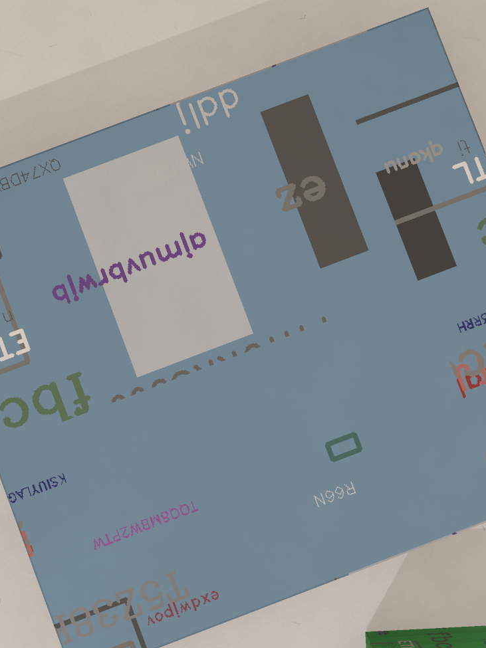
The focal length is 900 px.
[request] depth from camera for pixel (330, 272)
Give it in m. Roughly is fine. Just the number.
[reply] 0.31
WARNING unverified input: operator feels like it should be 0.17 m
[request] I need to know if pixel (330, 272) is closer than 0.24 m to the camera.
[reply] no
